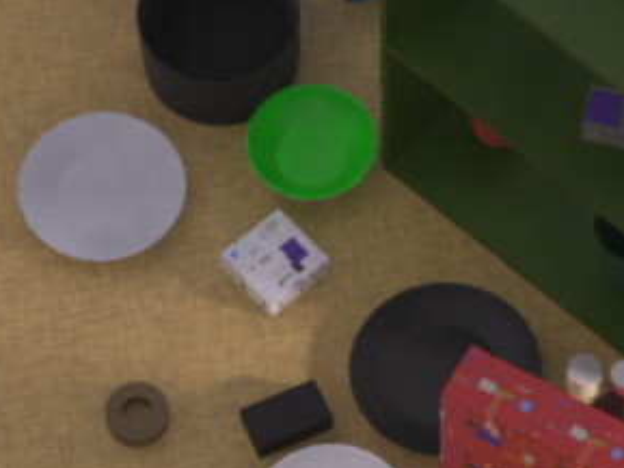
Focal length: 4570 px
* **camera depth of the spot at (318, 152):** 4.8 metres
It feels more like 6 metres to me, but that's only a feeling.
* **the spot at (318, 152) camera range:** 4.8 metres
